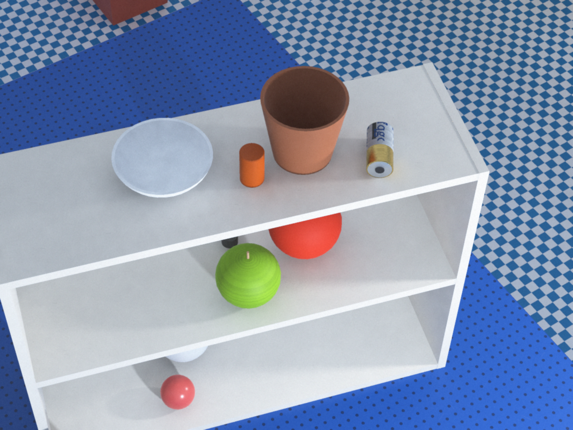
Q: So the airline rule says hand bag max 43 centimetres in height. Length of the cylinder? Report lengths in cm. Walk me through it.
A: Depth ~ 118.0 cm
Edges: (251, 143), (251, 187)
Size in the image = 187 - 143 = 44 px
Focal length ~ 1250 px
Actual size = depth * size in the image / focal length = 118.0 * 44 / 1250 = 4.2 cm
